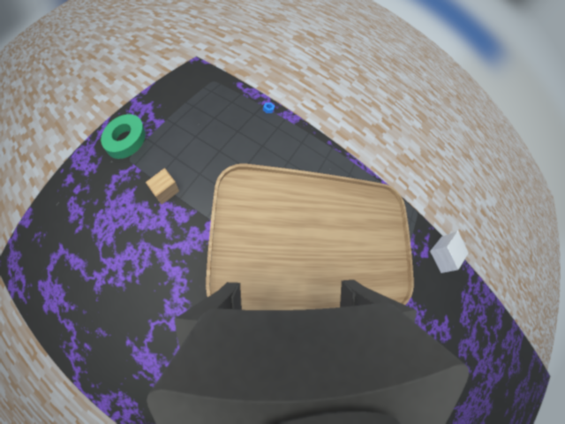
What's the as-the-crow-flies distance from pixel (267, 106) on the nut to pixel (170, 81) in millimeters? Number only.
185

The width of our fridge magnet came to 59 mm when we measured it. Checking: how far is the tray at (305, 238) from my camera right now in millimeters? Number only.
298

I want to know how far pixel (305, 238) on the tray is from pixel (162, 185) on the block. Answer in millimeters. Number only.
188

